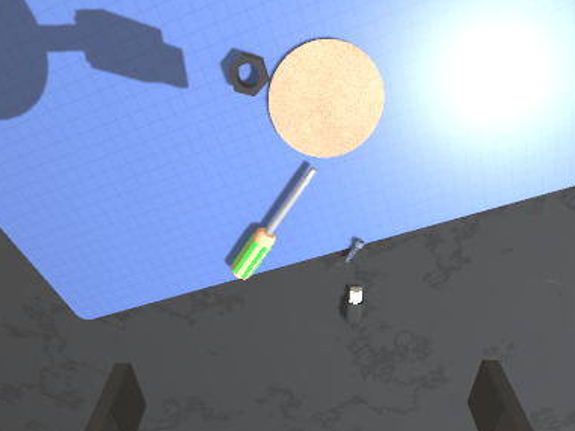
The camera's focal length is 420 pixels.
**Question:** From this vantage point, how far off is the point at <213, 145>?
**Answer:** The point at <213, 145> sits about 13.8 inches away.

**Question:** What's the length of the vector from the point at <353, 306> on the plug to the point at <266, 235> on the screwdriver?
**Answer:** The distance is about 4.9 inches.

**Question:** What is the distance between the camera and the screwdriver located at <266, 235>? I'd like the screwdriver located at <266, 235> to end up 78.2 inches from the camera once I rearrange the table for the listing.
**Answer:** It's about 14.6 inches away.

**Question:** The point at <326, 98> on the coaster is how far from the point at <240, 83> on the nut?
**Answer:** Around 2.6 inches.

